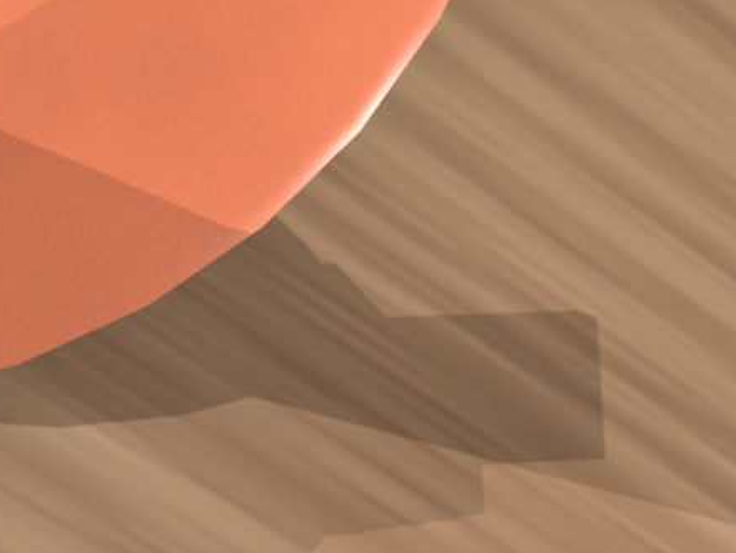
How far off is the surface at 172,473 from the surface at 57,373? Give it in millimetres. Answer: Around 23 millimetres
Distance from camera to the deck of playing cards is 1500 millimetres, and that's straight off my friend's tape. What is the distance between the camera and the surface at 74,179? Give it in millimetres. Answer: Around 118 millimetres
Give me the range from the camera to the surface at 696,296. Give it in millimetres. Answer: Around 129 millimetres
